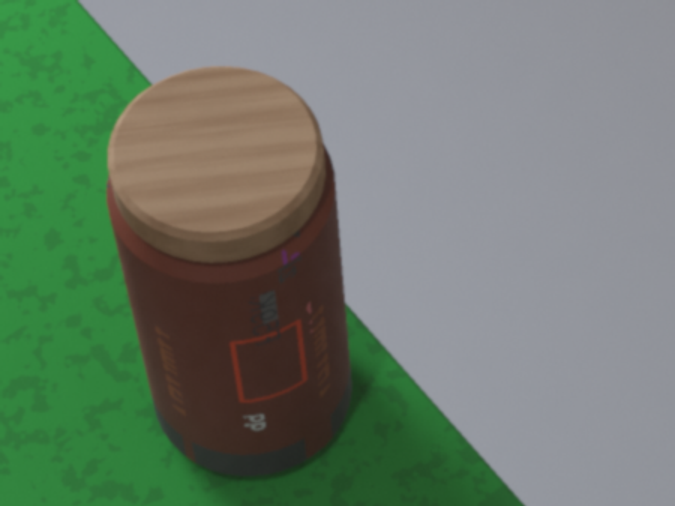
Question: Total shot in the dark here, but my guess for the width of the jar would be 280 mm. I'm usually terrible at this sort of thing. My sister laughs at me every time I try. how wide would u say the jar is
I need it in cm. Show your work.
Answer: Depth ~ 70.9 cm
Opposite edges: (128, 294), (339, 247)
Apparent span = sqrt((339 - 128)**2 + (294 - 247)**2) = 216 px
Focal length ~ 2290 px
Real span = depth * apparent span / focal length = 70.9 * 216 / 2290 = 6.7 cm
